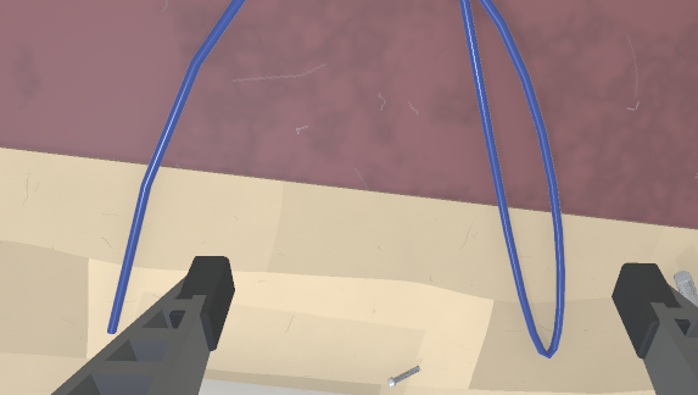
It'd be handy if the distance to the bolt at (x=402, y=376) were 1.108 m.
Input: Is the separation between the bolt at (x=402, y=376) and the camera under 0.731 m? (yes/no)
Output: Yes.
